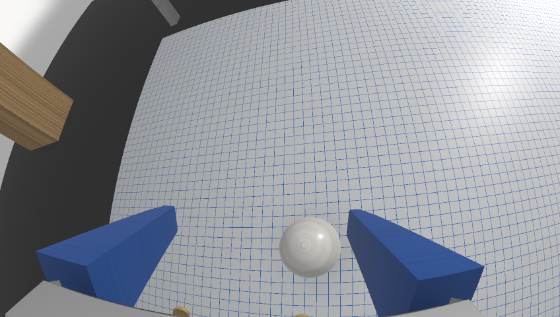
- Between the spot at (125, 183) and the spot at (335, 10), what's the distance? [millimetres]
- The distance is about 443 millimeters.
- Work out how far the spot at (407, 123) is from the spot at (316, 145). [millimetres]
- It's about 111 millimeters.
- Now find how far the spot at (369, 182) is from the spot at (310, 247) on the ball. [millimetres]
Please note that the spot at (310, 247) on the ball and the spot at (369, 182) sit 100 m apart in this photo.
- I think there's been a mix-up: it looks like 105 millimeters, not 100 m.
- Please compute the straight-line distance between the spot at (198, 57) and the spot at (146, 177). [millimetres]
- I'd say 227 millimeters.
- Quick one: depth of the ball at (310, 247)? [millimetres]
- 207 millimeters.
